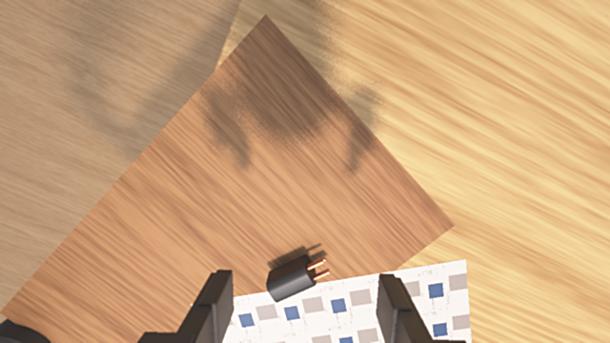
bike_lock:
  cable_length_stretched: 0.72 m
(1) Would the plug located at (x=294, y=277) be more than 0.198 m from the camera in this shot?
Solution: Yes.
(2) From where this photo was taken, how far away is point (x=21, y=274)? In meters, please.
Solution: 1.28 m.
